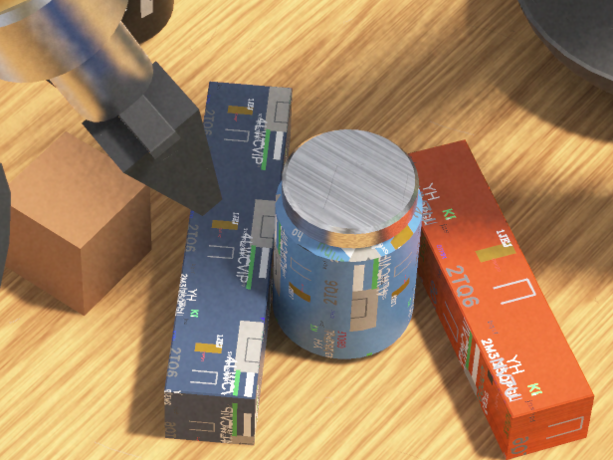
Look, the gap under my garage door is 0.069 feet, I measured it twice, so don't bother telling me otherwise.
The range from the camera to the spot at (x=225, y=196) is 4.7 feet.
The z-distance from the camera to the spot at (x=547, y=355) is 4.5 feet.
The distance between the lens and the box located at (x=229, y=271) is 4.6 feet.
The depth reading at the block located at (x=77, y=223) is 4.6 feet.
